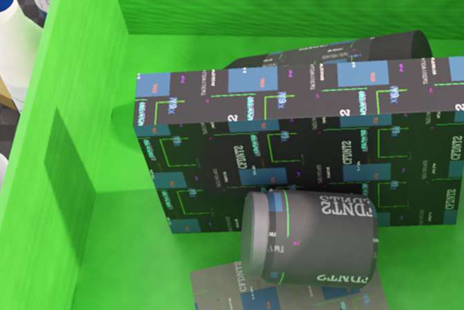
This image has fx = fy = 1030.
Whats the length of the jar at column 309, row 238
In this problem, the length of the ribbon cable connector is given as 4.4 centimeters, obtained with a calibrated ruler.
12.4 centimeters.
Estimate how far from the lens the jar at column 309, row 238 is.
87.9 centimeters.
